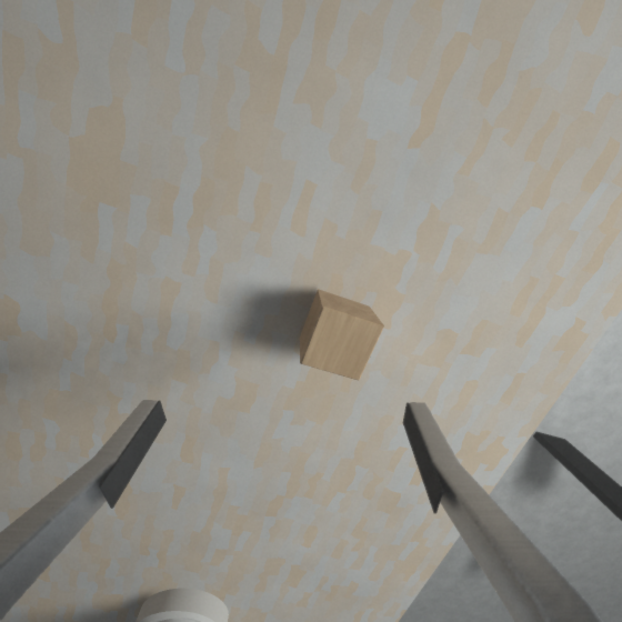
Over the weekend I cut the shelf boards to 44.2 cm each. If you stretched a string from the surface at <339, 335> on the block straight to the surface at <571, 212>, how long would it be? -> Straight line: 16.7 cm.
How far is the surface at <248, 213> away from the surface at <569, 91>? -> I'd say 19 cm.
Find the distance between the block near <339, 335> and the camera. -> Estimated at 15.6 cm.
